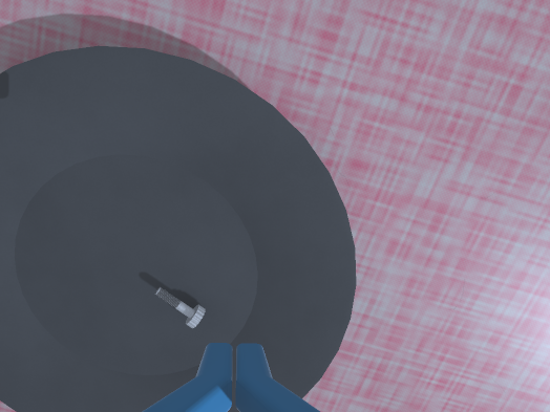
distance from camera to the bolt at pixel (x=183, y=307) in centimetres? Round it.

Around 22 centimetres.

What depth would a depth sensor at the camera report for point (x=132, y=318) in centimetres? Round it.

Close to 23 centimetres.

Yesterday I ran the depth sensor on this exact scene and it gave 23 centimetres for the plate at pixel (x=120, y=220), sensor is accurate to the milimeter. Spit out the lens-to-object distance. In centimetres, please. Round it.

The depth is 23 centimetres.

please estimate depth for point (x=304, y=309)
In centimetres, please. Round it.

24 centimetres from the camera.

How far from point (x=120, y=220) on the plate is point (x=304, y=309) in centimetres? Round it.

11 centimetres

